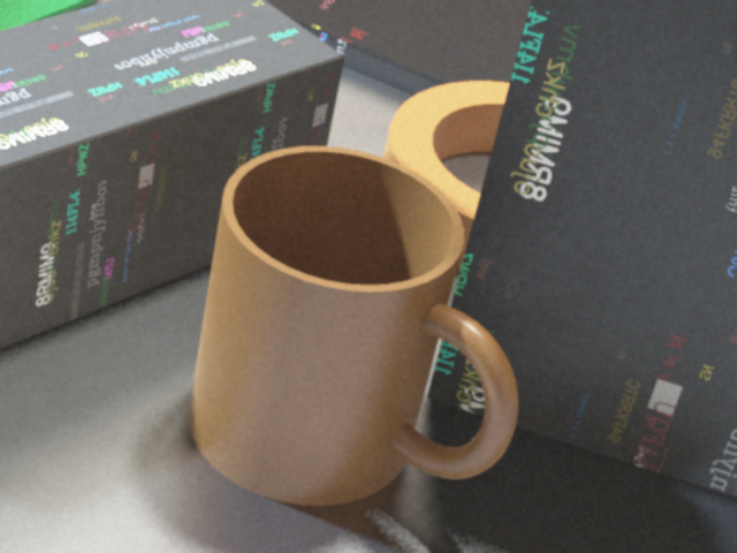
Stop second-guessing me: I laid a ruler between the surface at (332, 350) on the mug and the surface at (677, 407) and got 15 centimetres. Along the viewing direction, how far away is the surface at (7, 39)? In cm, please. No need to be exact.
about 70 centimetres
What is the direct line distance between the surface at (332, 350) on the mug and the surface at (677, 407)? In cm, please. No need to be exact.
15 centimetres
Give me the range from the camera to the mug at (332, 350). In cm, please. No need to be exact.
about 61 centimetres
